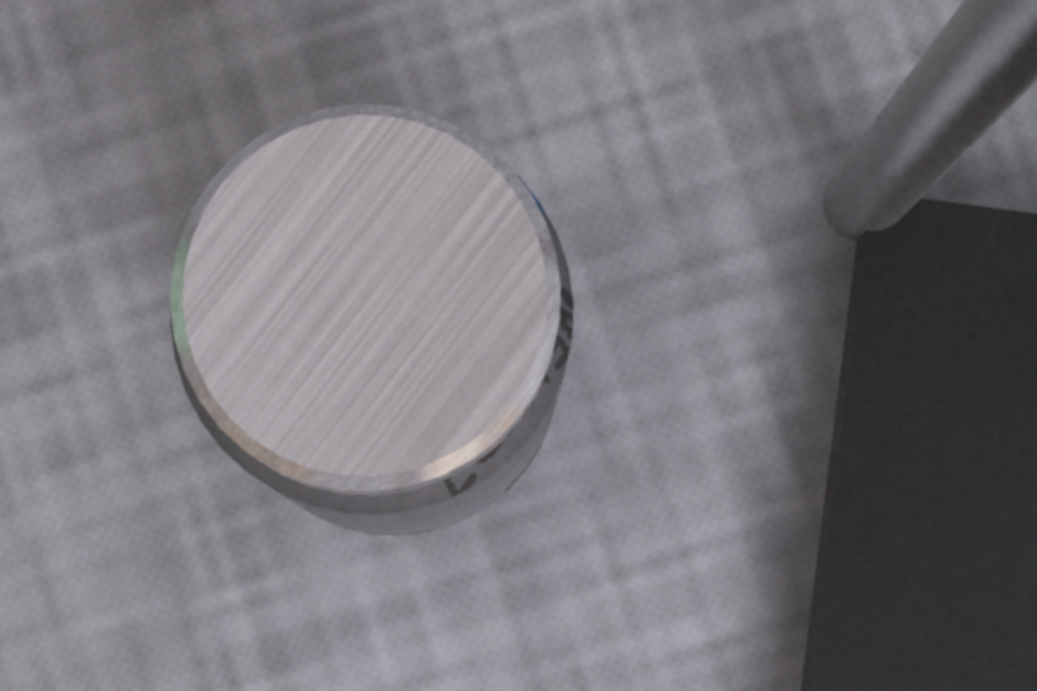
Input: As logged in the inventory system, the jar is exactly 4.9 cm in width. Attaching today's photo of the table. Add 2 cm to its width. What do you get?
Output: 6.9 cm.
